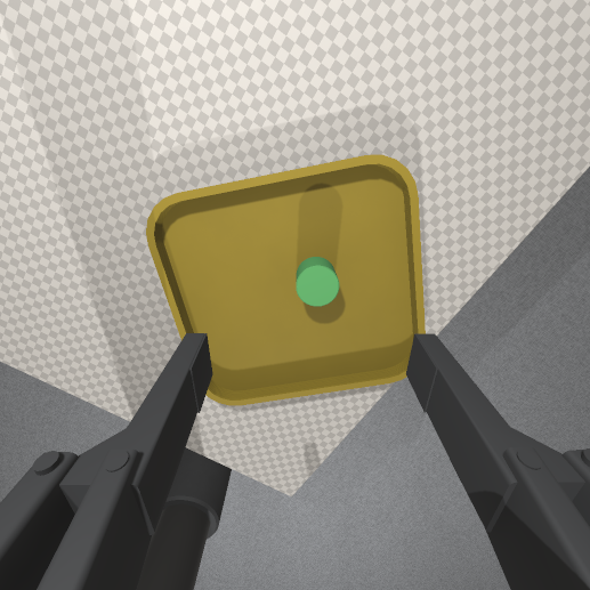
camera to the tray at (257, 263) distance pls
The range from the camera to the tray at (257, 263) is 29.4 centimeters.
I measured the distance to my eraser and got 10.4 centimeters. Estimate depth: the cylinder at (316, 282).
The camera is separated from the cylinder at (316, 282) by 26.5 centimeters.
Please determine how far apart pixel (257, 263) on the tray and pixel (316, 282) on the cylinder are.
The direct distance between pixel (257, 263) on the tray and pixel (316, 282) on the cylinder works out to 6.7 centimeters.
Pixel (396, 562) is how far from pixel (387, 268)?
A straight line from pixel (387, 268) to pixel (396, 562) would be 196.6 centimeters long.
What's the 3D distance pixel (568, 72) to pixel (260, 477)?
Measured in 3D, the distance from pixel (568, 72) to pixel (260, 477) is 52.4 centimeters.
